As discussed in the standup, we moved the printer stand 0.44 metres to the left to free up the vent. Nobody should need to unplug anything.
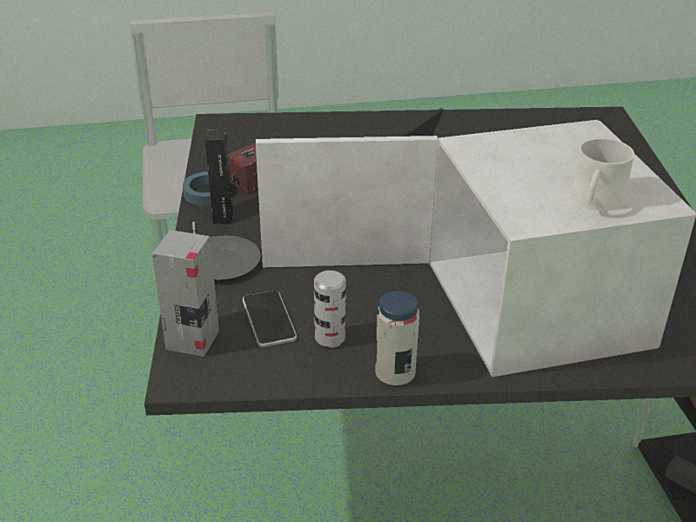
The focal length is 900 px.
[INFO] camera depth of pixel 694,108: 4.06 metres
